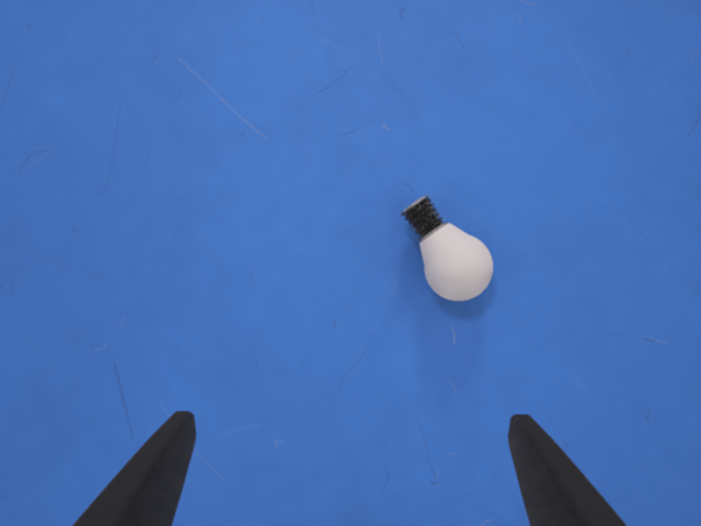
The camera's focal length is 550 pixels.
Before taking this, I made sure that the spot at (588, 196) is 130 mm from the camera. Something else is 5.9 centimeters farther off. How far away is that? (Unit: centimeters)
That would be 18.9 centimeters.

